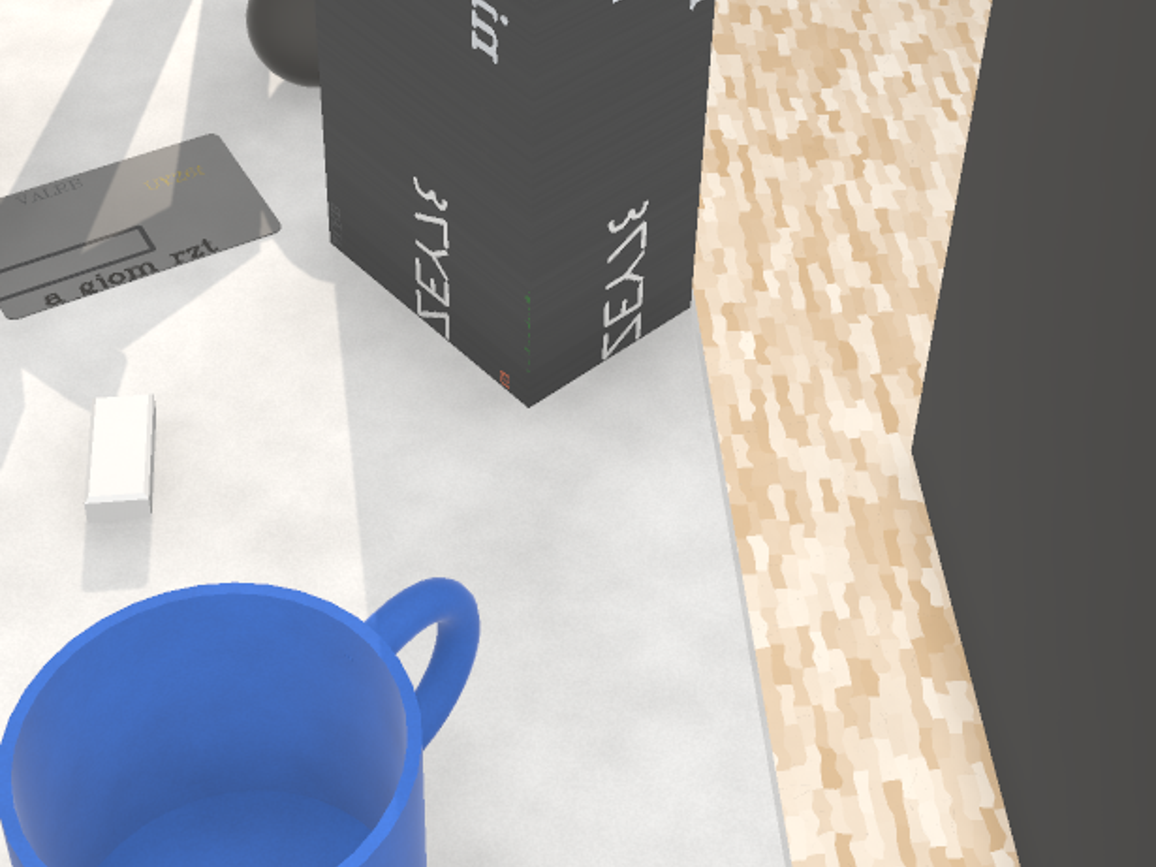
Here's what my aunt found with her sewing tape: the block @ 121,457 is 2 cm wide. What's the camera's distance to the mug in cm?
59.3 cm.
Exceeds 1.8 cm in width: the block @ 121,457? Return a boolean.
True
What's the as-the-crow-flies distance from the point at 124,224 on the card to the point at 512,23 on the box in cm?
22.4 cm.
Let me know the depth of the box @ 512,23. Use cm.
63.1 cm.
